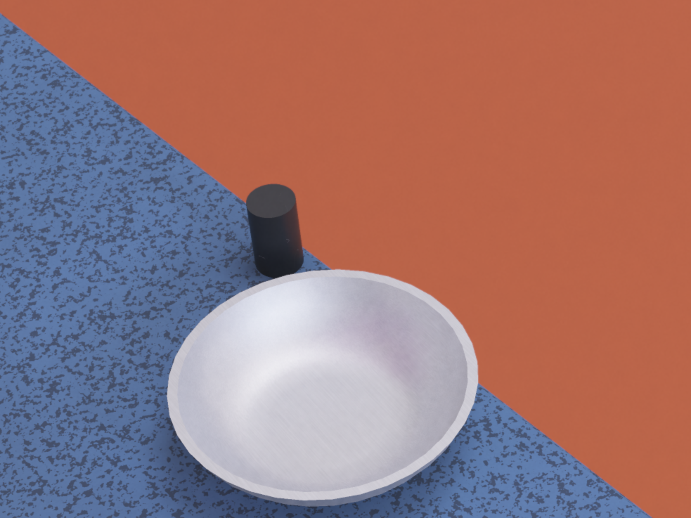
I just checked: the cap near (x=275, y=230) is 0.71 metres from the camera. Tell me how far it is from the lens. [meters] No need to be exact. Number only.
0.71
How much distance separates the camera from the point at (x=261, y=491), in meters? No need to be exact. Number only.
0.63
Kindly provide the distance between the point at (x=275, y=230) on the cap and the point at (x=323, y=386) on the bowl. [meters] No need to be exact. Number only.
0.06
